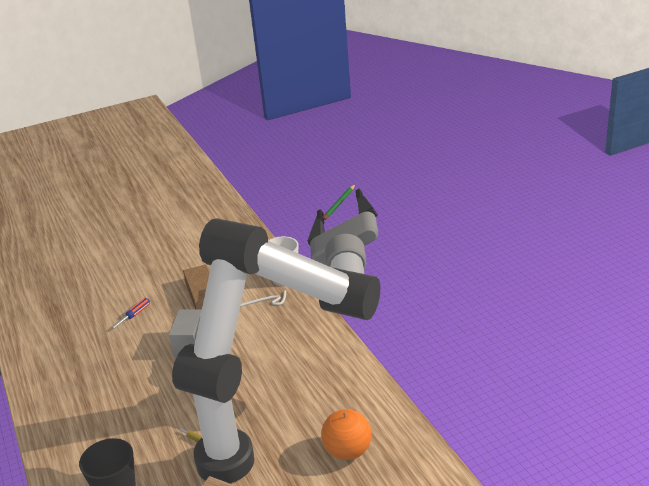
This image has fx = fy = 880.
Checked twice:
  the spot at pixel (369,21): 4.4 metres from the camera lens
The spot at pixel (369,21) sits 4.4 metres from the camera.
